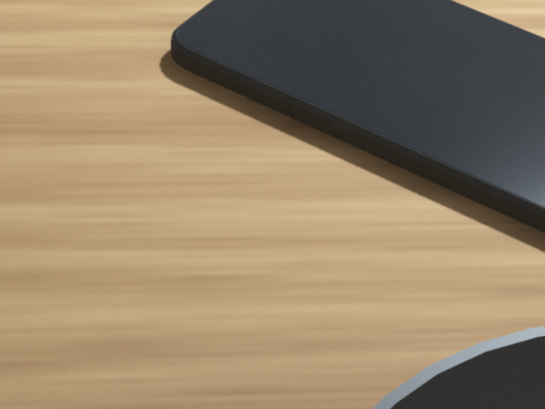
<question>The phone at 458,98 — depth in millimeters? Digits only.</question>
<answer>539</answer>
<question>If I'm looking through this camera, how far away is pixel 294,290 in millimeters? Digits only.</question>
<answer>483</answer>
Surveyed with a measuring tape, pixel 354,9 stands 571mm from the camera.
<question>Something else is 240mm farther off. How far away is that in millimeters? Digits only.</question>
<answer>811</answer>
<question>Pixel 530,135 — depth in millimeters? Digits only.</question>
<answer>527</answer>
